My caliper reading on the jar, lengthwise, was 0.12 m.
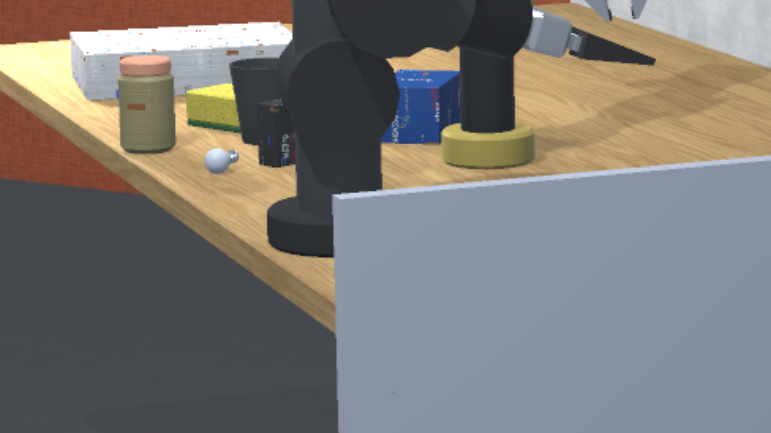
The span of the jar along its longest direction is 0.12 m.
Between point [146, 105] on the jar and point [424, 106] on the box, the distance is 0.34 m.
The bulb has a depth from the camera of 3.71 m.
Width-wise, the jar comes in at 0.07 m.
